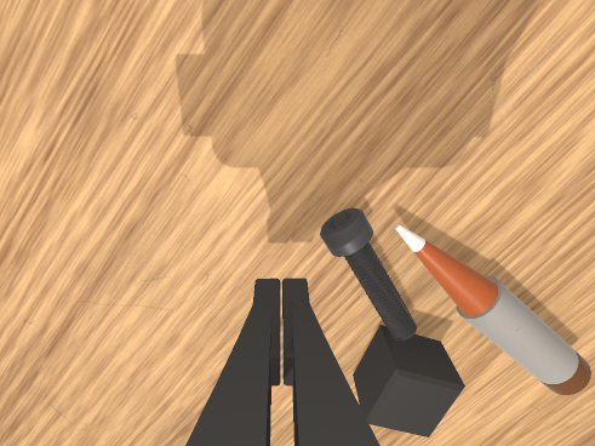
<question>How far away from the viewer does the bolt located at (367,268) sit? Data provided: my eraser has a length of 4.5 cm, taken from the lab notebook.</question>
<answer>13.2 cm</answer>
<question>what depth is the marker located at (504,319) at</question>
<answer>13.6 cm</answer>
